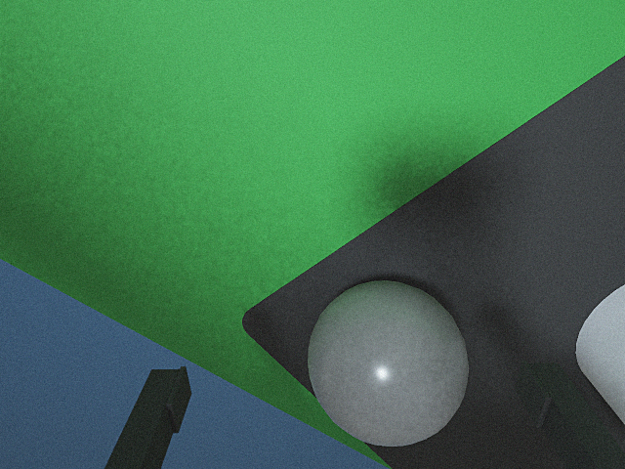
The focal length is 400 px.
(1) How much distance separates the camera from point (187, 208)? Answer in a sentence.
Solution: Measured from the camera, point (187, 208) is 180 mm away.
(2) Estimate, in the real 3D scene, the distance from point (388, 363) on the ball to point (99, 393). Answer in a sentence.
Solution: Measured in 3D, the distance from point (388, 363) on the ball to point (99, 393) is 1199 mm.
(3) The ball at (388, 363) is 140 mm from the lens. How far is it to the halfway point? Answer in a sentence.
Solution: That would be 70 mm.
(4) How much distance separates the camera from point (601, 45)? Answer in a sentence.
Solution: The z-distance from the camera to point (601, 45) is 149 mm.
